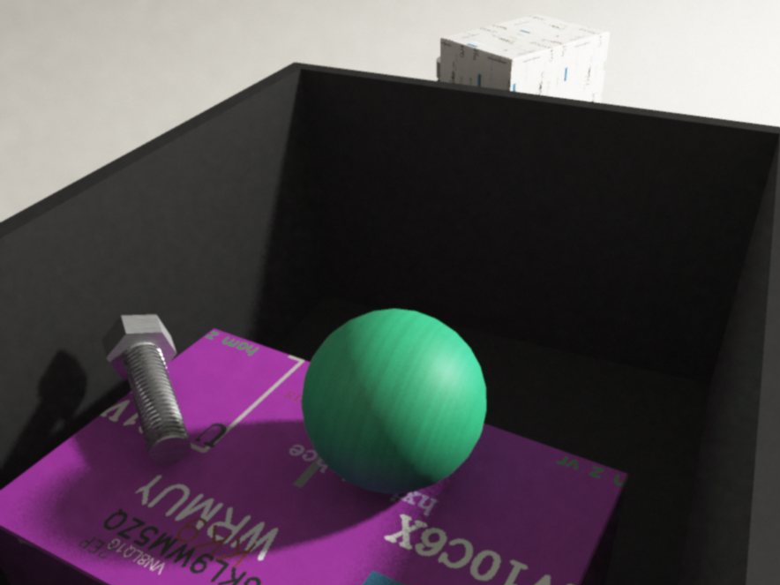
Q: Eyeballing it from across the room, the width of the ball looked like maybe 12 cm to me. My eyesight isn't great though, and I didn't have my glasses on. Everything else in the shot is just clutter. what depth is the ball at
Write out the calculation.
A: Real size ≈ 6.3 cm
Edges: (328, 336), (458, 466)
Size in pixels = √((458 - 328)² + (466 - 336)²) = 184 px
Focal length ≈ 760 px
Distance = focal length × real size / size in pixels = 760 × 6.3 / 184 = 26.0 cm
